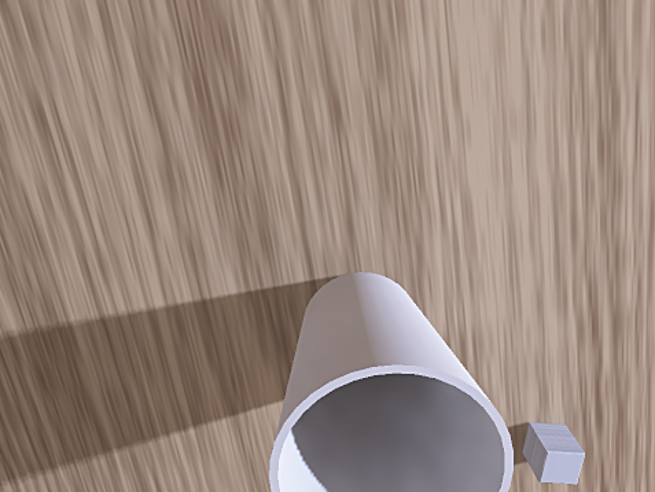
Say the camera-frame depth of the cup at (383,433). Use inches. 11.2 inches
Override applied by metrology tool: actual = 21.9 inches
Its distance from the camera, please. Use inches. 21.9 inches
